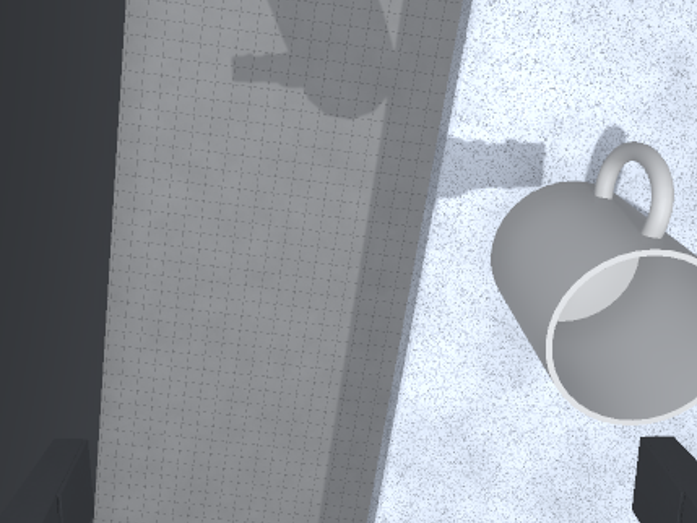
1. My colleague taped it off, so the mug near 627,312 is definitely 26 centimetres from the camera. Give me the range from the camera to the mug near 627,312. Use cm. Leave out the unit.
26
